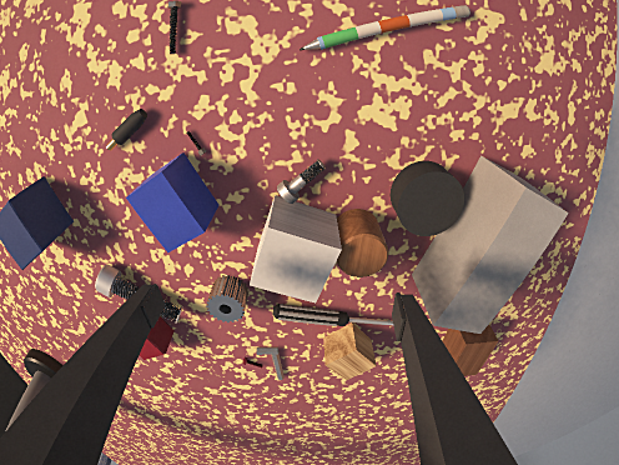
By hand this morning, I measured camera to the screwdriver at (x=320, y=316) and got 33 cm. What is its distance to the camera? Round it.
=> That's given as 33 cm.
